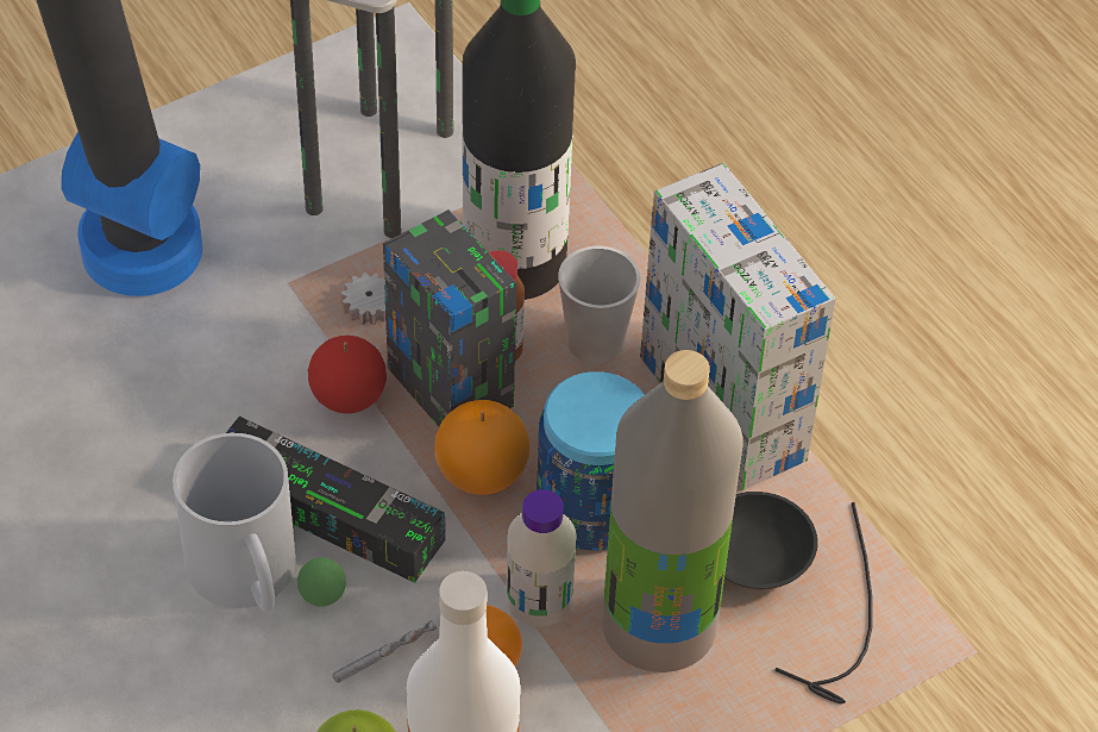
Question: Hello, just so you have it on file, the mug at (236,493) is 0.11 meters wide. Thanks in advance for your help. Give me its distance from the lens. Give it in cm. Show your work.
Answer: Actual size = 11.0 cm (given)
Edge pixels: (179, 528), (290, 518)
Size in the image = sqrt((290 - 179)**2 + (528 - 518)**2) = 111 px
Focal length ~ 2620 px
Depth = focal length * actual size / size in the image = 2620 * 11.0 / 111 = 259.6 cm
